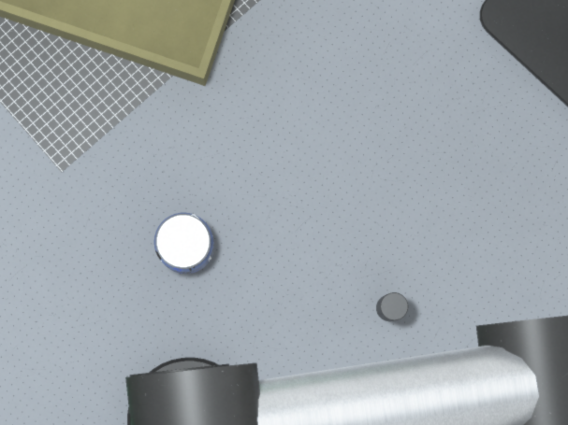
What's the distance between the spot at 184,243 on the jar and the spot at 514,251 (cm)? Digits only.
37
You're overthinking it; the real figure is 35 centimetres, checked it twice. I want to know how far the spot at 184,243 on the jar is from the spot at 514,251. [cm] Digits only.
35
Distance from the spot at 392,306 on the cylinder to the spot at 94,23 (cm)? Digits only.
43
